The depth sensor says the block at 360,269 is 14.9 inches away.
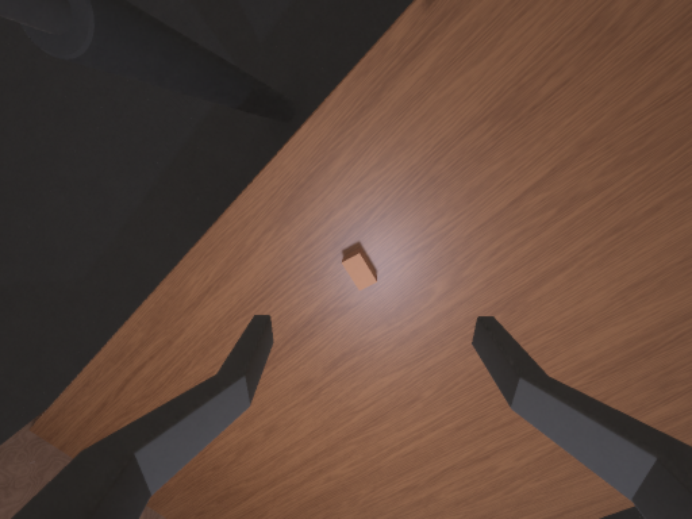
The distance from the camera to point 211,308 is 17.6 inches.
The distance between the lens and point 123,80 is 43.8 inches.
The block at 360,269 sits 14.9 inches from the camera.
